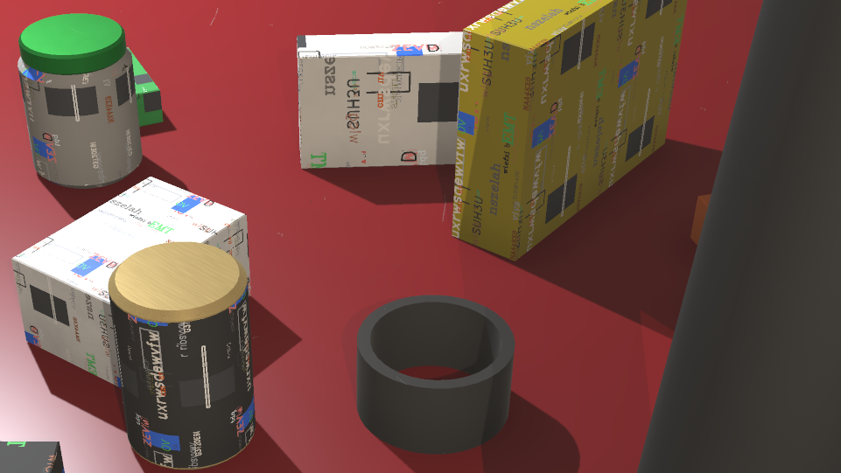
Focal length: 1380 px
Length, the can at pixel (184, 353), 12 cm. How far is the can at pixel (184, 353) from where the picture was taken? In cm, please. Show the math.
Real size ≈ 12.0 cm, as given
Opposite edges: (172, 242), (202, 468)
Size in pixels = √((202 − 172)² + (468 − 242)²) = 228 px
Distance = focal length × real size / size in pixels = 1380 × 12.0 / 228 = 72.6 cm
